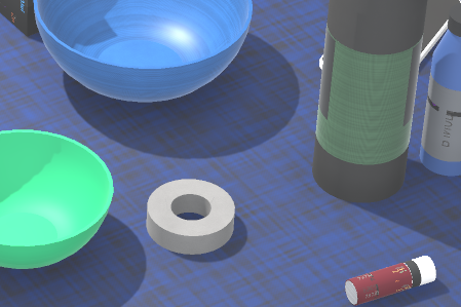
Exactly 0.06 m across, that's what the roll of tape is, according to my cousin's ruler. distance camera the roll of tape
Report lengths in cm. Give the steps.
Physical span ~ 6.0 cm (your figure)
Edge pixels: (146, 214), (234, 219)
Span in the image = sqrt((234 - 146)**2 + (219 - 214)**2) = 88 px
Focal length ~ 2620 px
Depth = focal length * physical span / span in the image = 2620 * 6.0 / 88 = 178.6 cm
